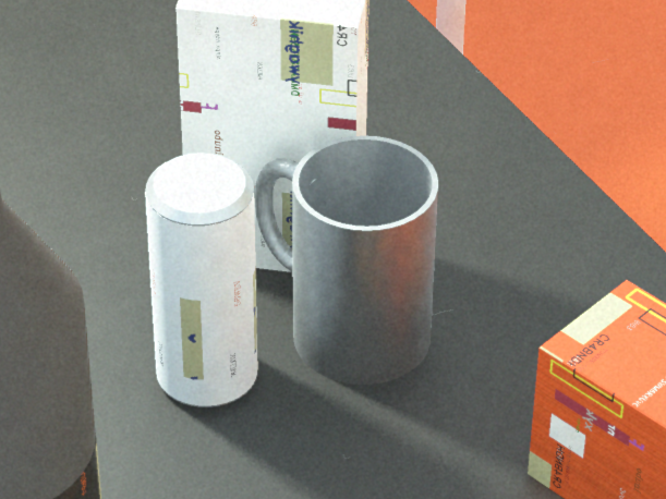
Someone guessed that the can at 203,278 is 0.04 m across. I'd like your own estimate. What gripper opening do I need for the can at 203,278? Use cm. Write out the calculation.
Depth ~ 123.9 cm
Edge pixels: (151, 282), (256, 278)
Size in pixels = sqrt((256 - 151)**2 + (282 - 278)**2) = 105 px
Focal length ~ 2480 px
Physical size = depth * size in pixels / focal length = 123.9 * 105 / 2480 = 5.2 cm
